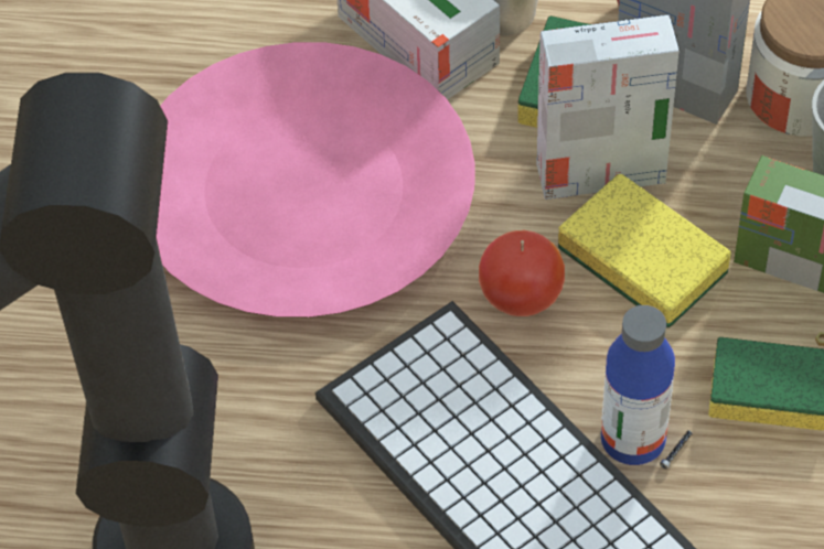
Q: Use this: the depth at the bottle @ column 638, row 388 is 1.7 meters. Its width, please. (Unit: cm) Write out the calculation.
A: Distance from the camera = 170.0 cm, as given
Opposite edges: (605, 382), (672, 388)
Size in the image = √((672 − 605)² + (388 − 382)²) = 67 px
Focal length ≈ 2440 px
Real size = distance from the camera × size in the image / focal length = 170.0 × 67 / 2440 = 4.7 cm
